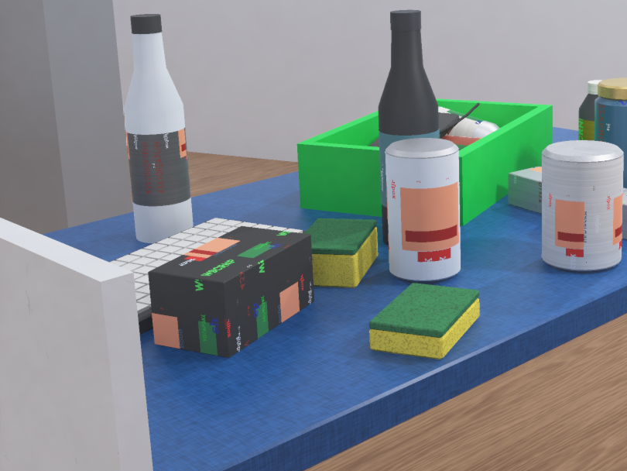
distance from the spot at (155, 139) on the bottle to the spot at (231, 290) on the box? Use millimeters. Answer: 318
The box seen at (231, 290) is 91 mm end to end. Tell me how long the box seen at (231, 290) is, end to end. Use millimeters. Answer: 91
